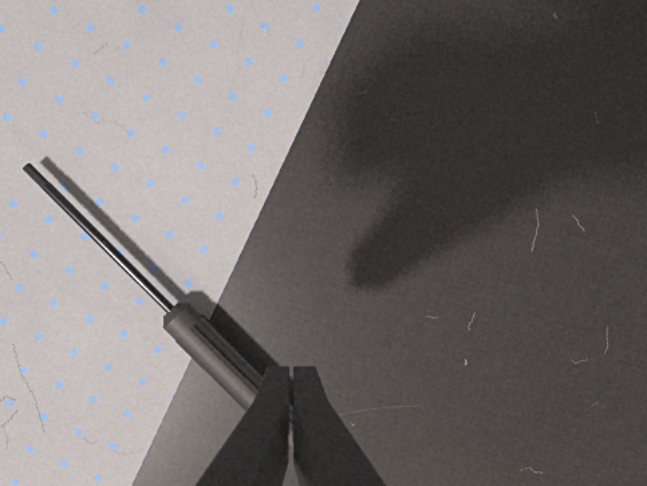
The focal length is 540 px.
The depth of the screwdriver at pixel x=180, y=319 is 19.9cm.
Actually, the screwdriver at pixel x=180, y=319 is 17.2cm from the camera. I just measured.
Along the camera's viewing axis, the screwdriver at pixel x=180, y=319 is 17.2cm out.
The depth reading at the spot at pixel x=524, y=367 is 19.7cm.
